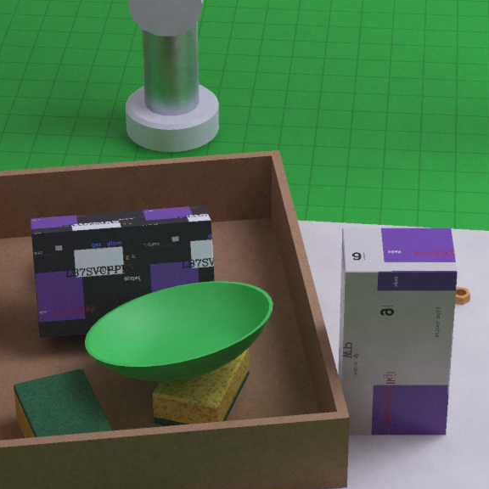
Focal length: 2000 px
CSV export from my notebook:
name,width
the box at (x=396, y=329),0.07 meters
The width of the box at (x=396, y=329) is 0.07 meters.
